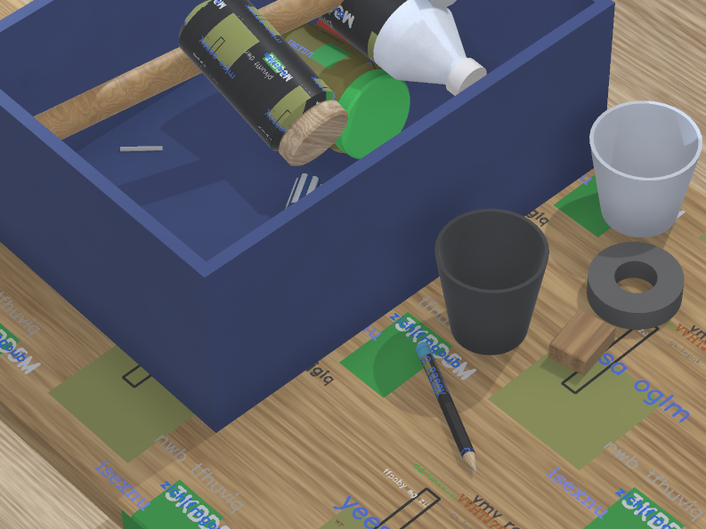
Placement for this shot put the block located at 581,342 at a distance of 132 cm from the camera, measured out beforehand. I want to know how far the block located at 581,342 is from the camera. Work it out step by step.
Depth ≈ 132.0 cm (as stated)
So the depth is 132.0 cm.
